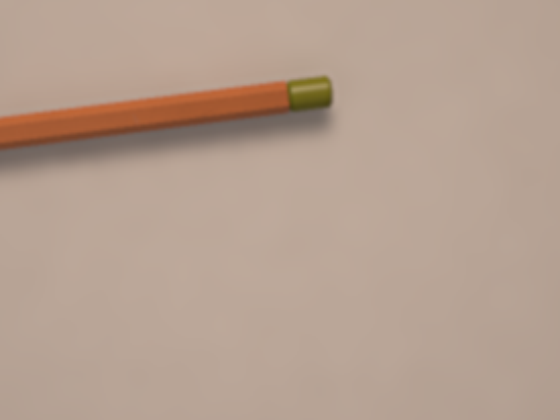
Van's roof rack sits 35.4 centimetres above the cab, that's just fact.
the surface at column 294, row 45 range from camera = 21.7 centimetres.
